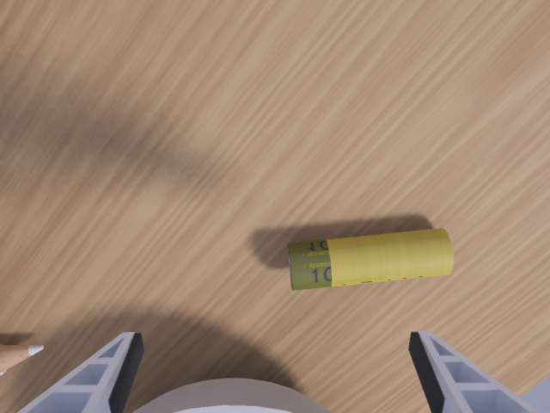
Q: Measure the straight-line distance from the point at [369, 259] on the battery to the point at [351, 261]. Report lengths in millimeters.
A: About 8 millimeters
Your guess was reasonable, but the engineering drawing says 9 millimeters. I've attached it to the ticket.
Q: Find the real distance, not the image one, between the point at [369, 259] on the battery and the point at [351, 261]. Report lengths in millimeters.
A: 9 millimeters
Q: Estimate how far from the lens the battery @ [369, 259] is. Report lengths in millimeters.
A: About 232 millimeters
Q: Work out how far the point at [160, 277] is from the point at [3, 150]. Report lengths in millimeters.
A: About 99 millimeters
